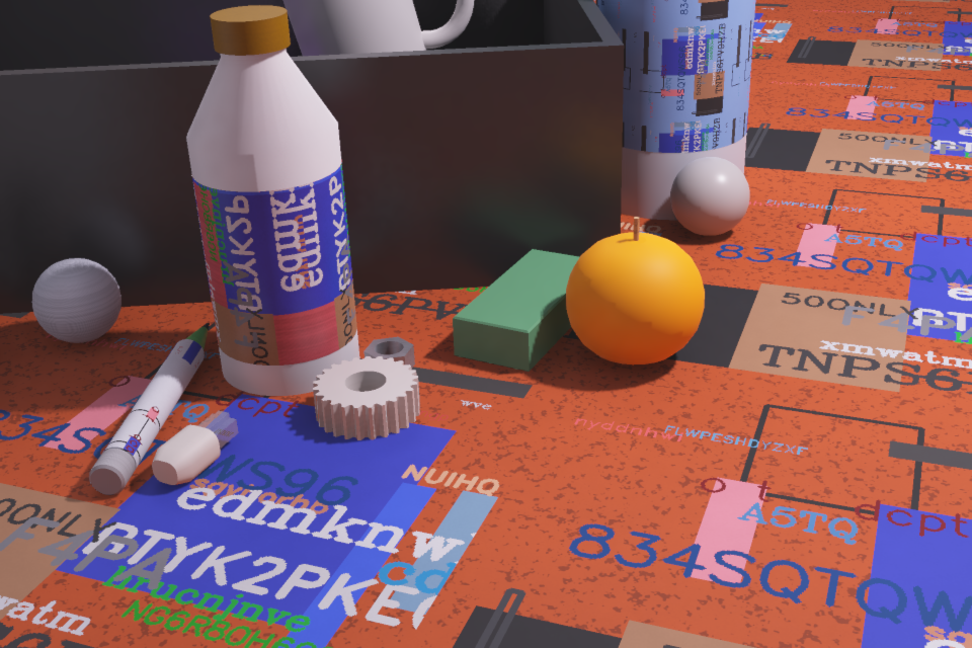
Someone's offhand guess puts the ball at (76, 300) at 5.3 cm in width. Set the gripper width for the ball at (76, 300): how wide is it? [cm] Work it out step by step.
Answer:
Depth ≈ 54.5 cm
Edge pixels: (32, 300), (120, 300)
Size in pixels = 120 − 32 = 88 px
Focal length ≈ 1180 px
Real size = depth × size in pixels ÷ focal length = 54.5 × 88 ÷ 1180 = 4.1 cm
